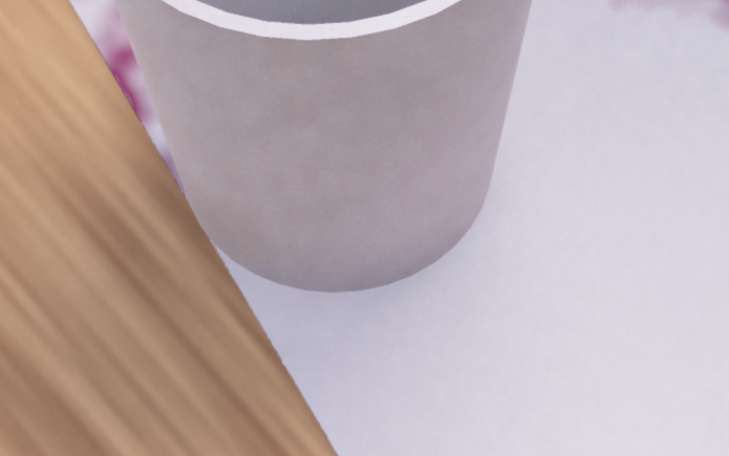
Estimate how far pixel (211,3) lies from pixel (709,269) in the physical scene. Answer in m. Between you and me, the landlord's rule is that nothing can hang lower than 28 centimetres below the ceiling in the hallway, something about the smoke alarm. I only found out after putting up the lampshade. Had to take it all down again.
0.103
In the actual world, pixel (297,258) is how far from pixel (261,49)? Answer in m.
0.077
